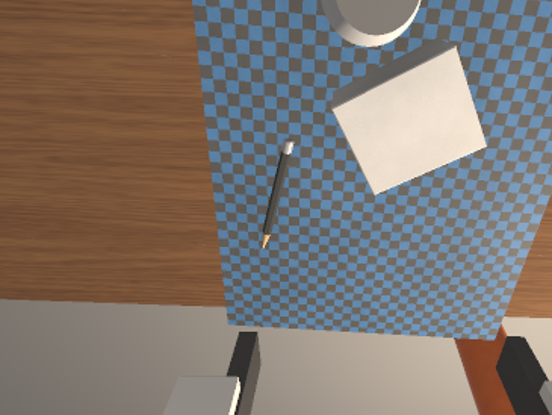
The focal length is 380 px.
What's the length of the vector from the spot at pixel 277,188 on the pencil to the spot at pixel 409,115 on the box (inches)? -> ~4.8 inches.
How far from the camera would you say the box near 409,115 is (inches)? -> ~8.5 inches.
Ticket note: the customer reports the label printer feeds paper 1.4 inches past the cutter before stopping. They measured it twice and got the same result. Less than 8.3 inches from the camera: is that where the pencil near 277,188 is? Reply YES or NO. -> NO.
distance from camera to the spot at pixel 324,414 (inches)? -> ~59.4 inches.
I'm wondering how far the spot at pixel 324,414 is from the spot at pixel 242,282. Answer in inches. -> ~55.4 inches.
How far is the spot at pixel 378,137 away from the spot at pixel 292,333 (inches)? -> ~47.2 inches.
